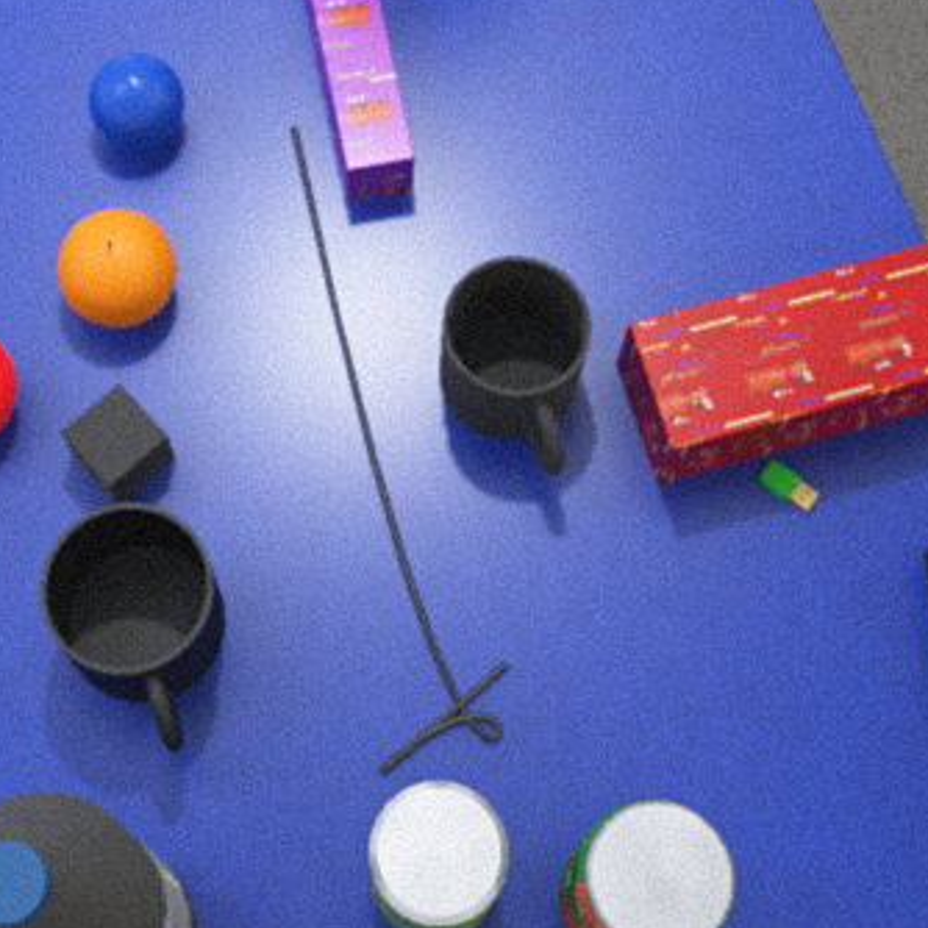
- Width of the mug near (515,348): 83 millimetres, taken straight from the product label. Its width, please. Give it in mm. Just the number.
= 83
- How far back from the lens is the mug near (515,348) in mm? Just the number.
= 1139
